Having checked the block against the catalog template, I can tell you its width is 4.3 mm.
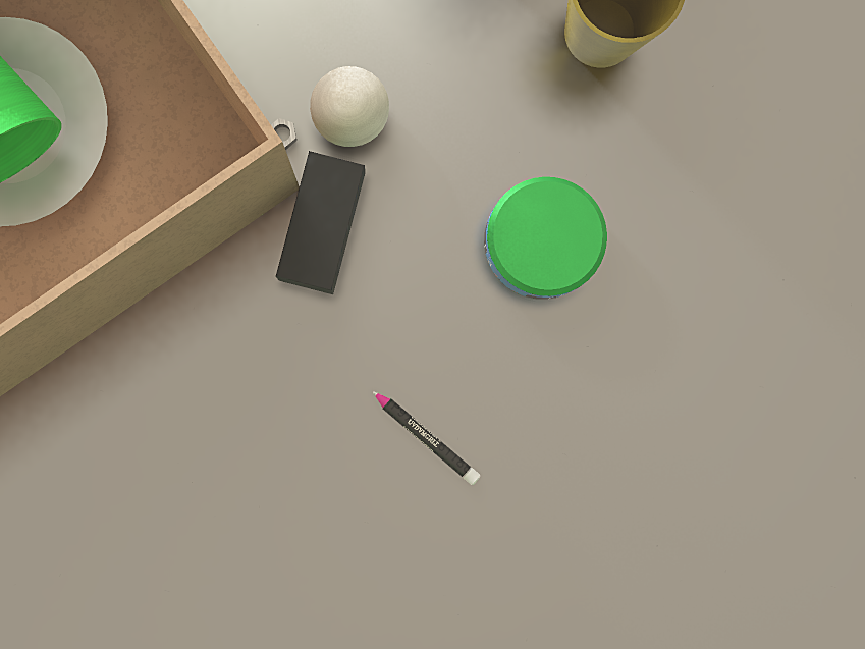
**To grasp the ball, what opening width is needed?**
about 5.5 cm

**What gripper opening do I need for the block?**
About 4.3 cm, going by the photo. Is 4.3 mm a typo?

